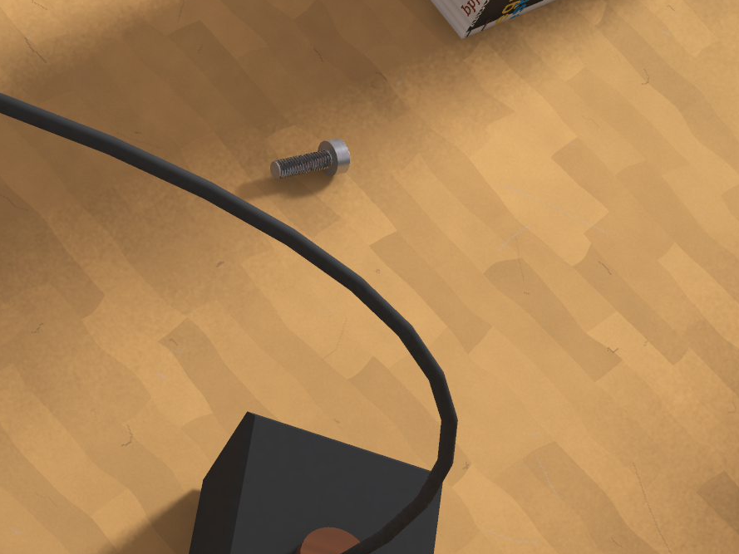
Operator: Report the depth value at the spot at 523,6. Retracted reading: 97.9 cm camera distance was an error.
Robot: 92.5 cm
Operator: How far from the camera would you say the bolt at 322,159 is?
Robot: 85.2 cm
